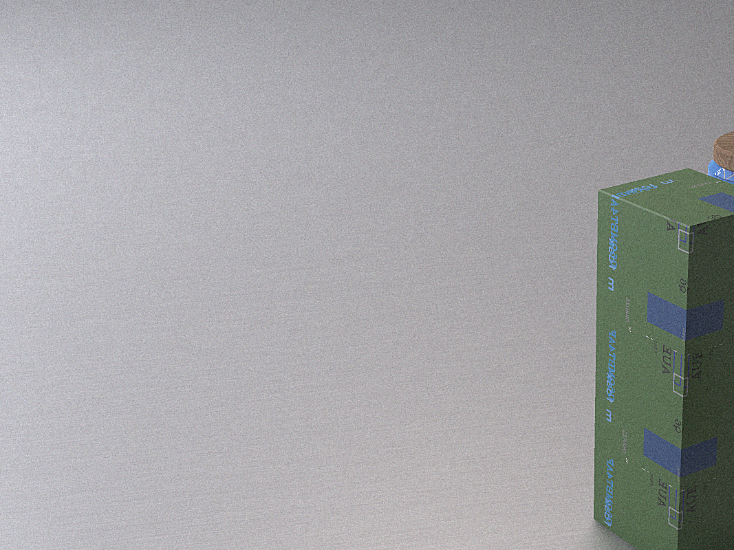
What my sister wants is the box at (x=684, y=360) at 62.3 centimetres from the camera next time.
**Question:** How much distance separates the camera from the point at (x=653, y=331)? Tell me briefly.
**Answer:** The point at (x=653, y=331) sits about 75.3 centimetres away.

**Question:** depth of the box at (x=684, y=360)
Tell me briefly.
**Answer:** 73.6 centimetres.

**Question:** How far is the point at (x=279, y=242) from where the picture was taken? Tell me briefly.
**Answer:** About 128.7 centimetres from the camera.

